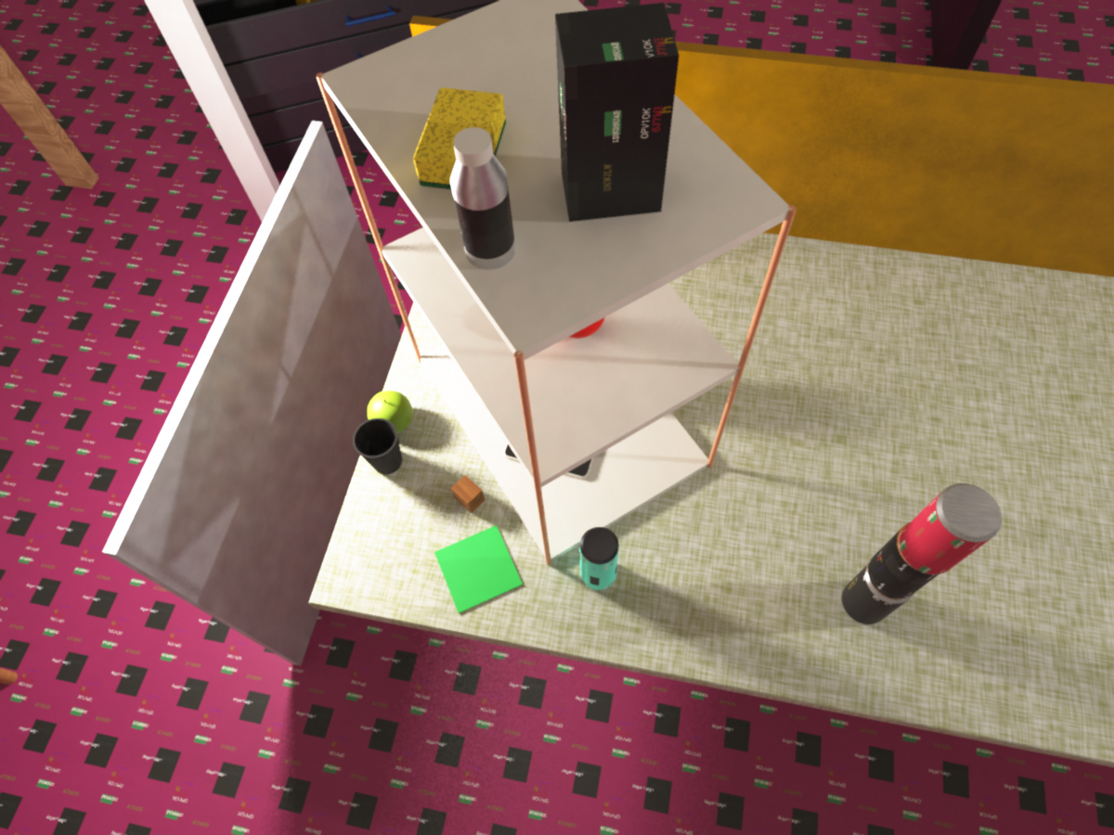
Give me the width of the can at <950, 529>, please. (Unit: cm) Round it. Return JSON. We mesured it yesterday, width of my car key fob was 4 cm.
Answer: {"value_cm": 7}
